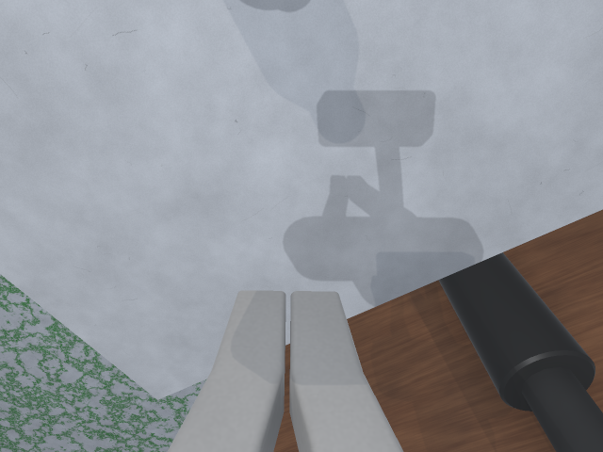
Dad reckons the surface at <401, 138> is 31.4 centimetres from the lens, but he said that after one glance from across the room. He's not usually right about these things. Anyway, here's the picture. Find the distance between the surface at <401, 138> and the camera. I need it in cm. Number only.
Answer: 27.3
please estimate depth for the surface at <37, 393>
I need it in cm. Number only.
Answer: 162.6
